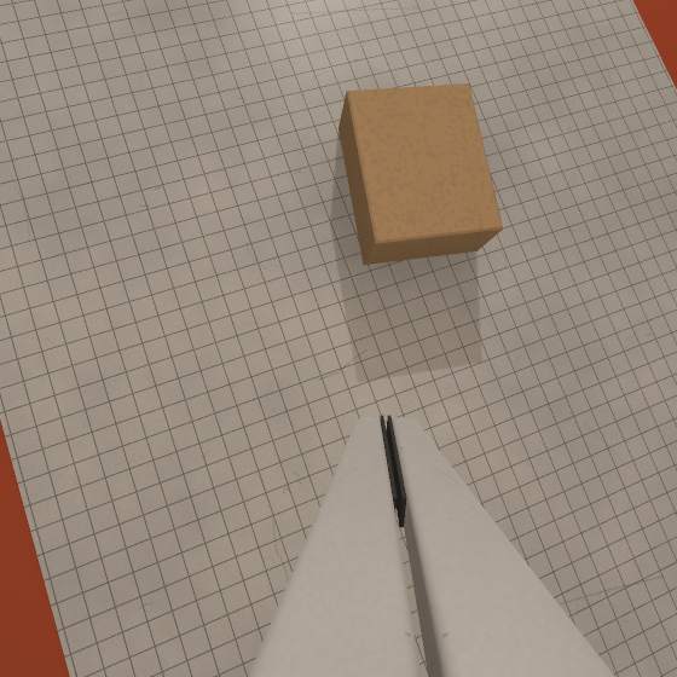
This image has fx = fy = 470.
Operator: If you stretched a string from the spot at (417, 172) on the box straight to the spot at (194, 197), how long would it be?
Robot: about 9.1 cm
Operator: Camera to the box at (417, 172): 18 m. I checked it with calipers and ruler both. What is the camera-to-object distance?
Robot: That 18 m doesn't fit this picture. I'd estimate 18.3 cm.
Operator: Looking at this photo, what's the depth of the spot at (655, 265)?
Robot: about 22 cm
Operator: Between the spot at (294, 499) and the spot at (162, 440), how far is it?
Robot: about 5.4 cm
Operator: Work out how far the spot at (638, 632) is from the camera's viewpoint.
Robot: about 18.9 cm
